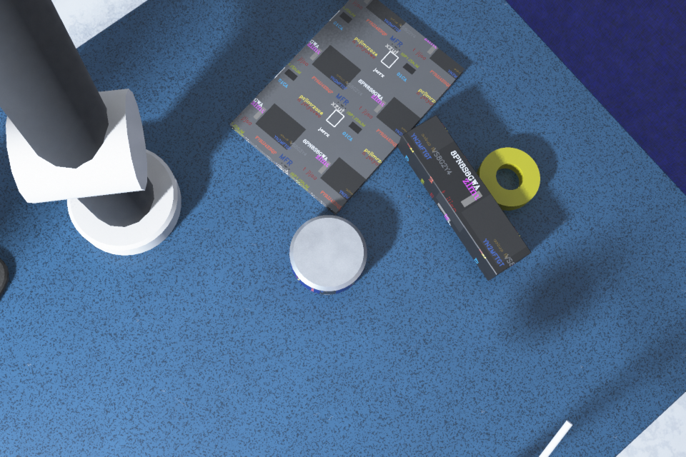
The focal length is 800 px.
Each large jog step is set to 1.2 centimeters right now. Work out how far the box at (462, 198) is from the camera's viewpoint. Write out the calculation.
Real size ≈ 5.7 cm
Endpoints: (440, 211), (483, 183)
Apparent size = √((483 − 440)² + (211 − 183)²) = 51 px
Distance = focal length × real size ÷ apparent size = 800 × 5.7 ÷ 51 = 89.4 cm
